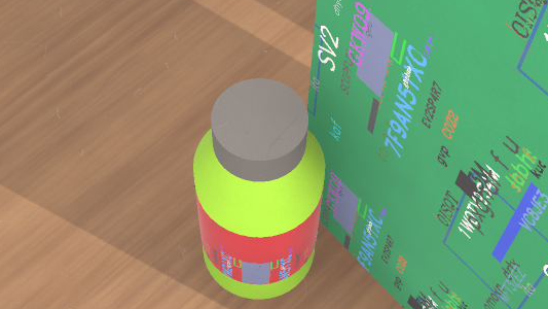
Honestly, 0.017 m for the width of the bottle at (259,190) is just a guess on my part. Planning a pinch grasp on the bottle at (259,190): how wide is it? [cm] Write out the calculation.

Distance from the camera ≈ 29.7 cm
Opposite edges: (195, 189), (322, 189)
Span in pixels = 322 - 195 = 127 px
Focal length ≈ 910 px
Real span = distance from the camera × span in pixels / focal length = 29.7 × 127 / 910 = 4.1 cm
